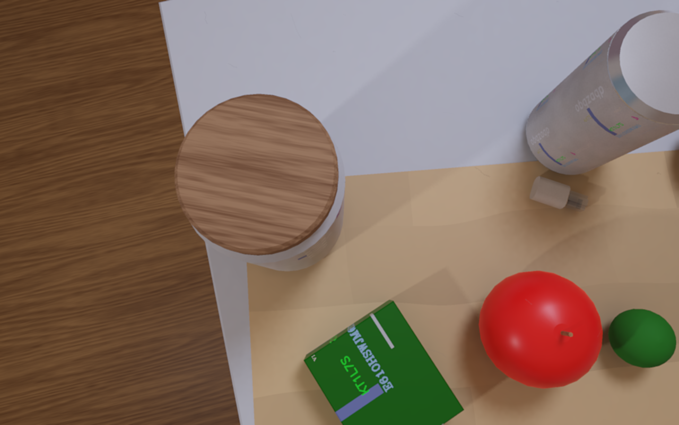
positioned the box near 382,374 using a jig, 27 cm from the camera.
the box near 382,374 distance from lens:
27 cm
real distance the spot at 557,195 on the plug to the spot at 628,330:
8.9 cm
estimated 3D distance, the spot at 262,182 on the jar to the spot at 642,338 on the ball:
23.3 cm
